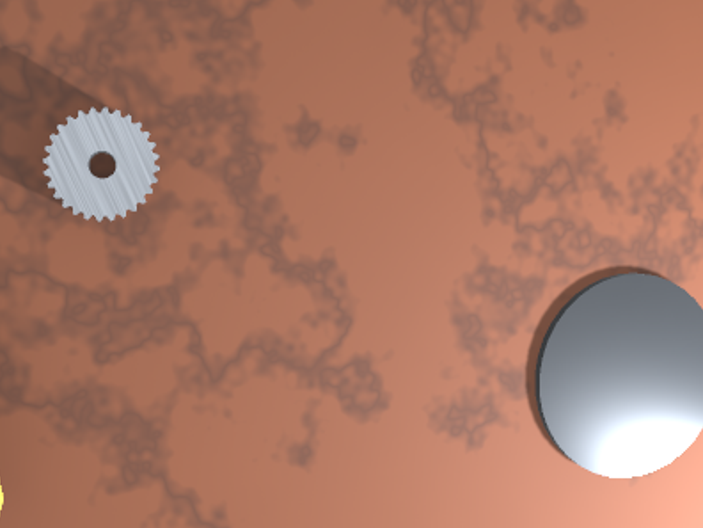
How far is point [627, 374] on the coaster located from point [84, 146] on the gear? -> 279mm.
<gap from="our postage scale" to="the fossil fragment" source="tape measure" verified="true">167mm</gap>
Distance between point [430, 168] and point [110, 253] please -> 148mm.
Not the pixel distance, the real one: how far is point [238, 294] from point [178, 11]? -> 123mm.
